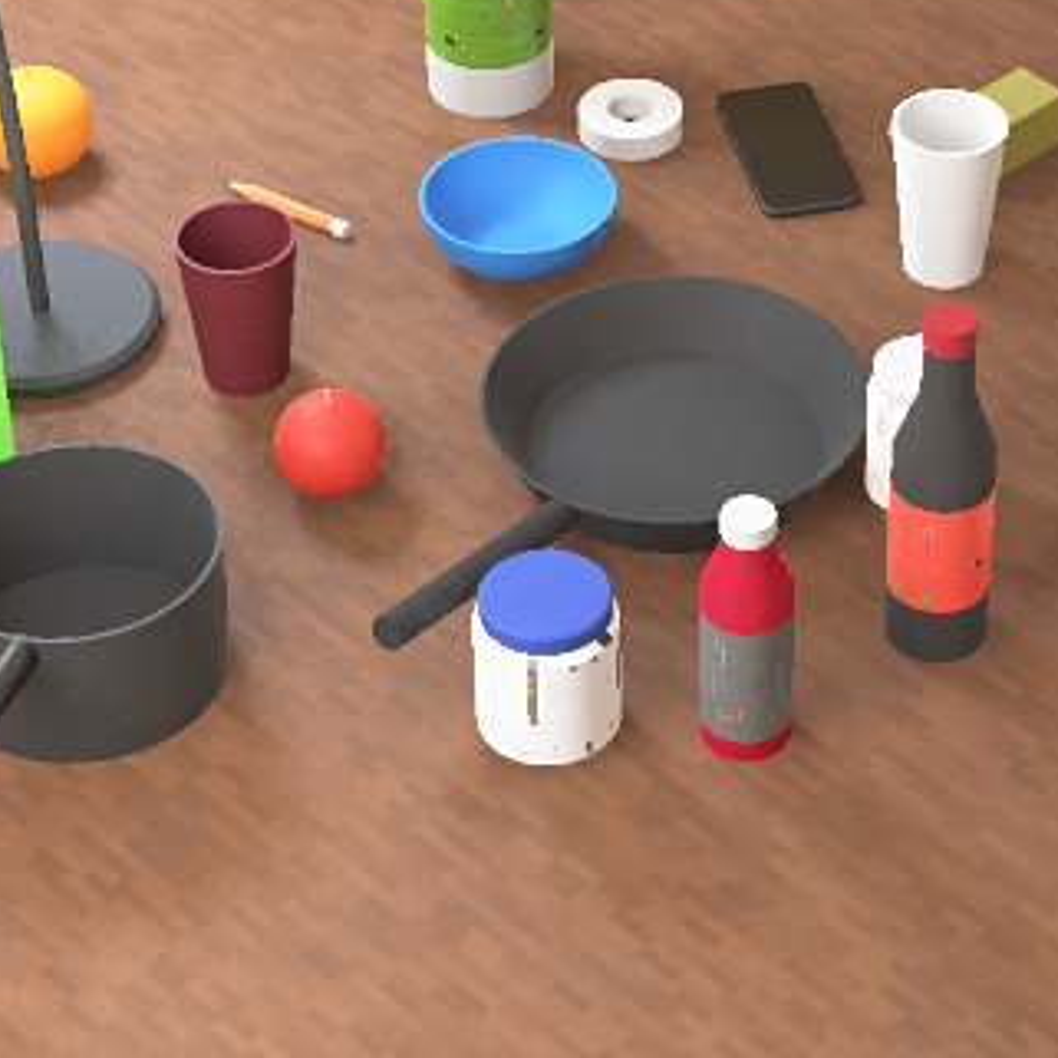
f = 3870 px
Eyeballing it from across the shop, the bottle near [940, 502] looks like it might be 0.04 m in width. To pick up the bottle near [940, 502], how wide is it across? 0.06 m.
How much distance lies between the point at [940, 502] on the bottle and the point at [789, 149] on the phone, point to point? 0.52 m.
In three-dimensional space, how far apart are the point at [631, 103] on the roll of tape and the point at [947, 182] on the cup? 0.3 m.
